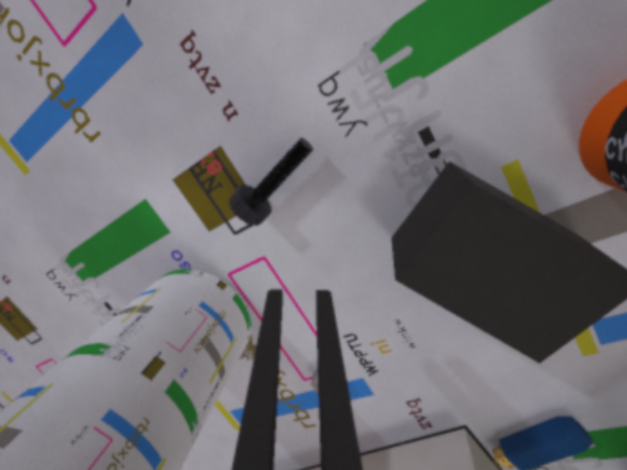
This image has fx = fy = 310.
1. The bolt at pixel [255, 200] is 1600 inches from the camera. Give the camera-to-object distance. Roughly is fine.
About 5 inches, going by the photo. Is 1600 inches a typo?
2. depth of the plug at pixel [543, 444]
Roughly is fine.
approx. 7 inches
